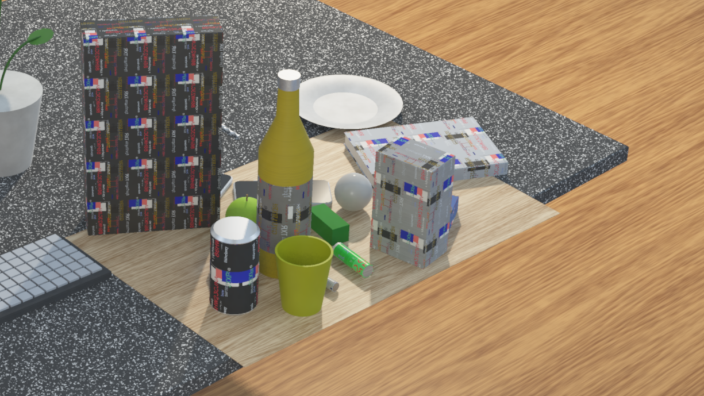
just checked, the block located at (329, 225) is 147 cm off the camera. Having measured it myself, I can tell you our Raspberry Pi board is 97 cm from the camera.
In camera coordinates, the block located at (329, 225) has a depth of 147 cm.
